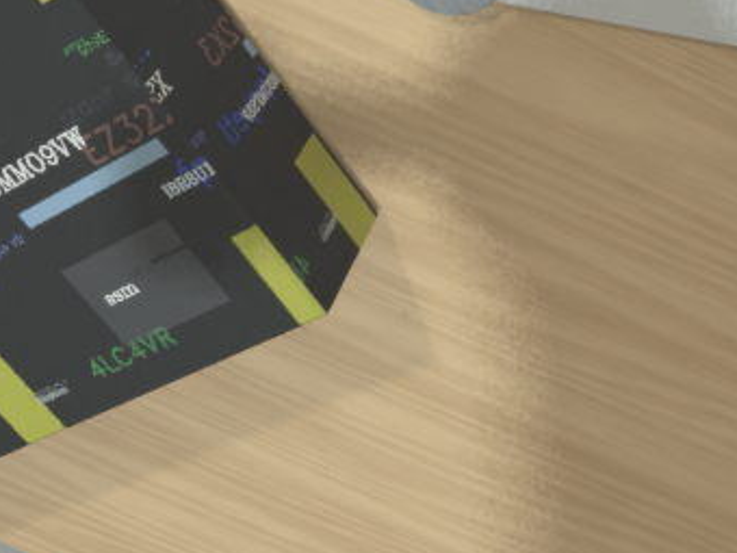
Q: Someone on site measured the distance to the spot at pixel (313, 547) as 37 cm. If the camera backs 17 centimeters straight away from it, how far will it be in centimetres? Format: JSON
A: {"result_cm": 54}
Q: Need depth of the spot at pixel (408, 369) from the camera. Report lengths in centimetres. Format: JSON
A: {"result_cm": 32.6}
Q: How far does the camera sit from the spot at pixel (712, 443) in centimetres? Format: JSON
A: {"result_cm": 31.4}
